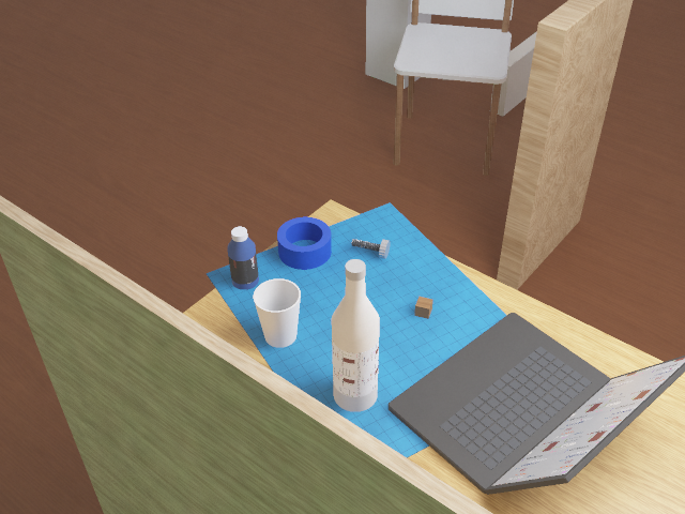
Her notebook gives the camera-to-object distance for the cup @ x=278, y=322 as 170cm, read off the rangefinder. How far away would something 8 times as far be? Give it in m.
That would be 13.6 m.
